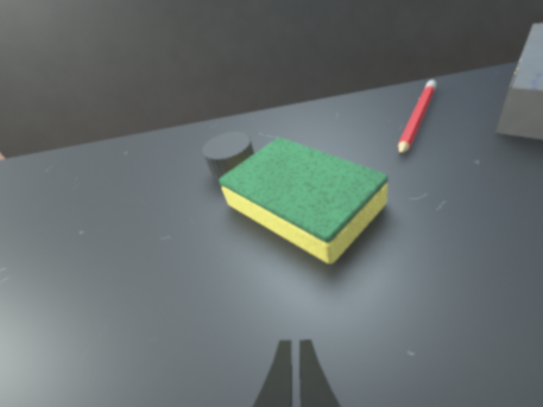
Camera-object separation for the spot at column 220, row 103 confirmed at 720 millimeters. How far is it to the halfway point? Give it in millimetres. That comes to 360 millimeters.
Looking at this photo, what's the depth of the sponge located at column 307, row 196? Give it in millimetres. 206 millimeters from the camera.
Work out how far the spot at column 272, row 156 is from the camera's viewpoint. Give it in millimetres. The depth is 249 millimeters.
